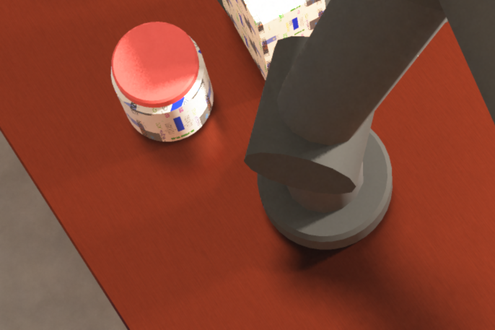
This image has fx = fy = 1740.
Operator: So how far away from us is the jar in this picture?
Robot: Roughly 4.9 feet.
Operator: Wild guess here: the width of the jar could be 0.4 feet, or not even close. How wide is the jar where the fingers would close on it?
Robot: Roughly 0.3 feet.
